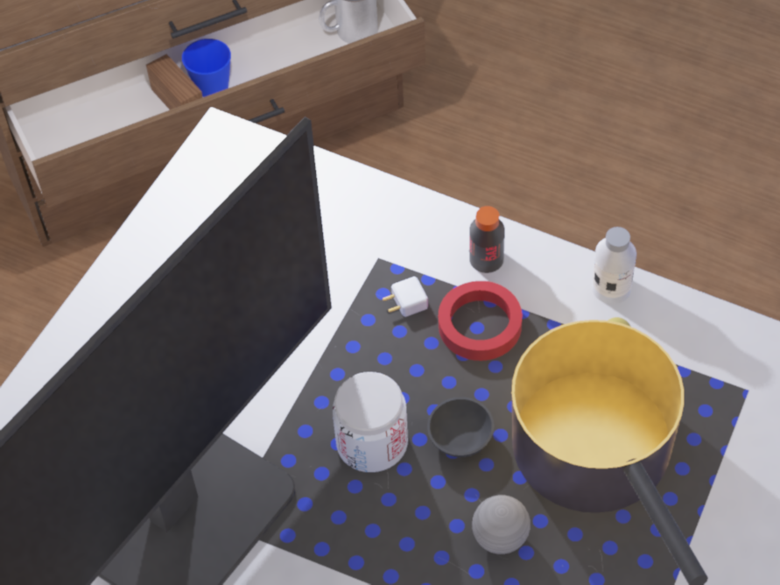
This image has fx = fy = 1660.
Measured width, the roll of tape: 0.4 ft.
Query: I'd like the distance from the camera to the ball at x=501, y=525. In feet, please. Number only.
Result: 7.2
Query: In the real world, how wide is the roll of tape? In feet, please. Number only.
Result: 0.4
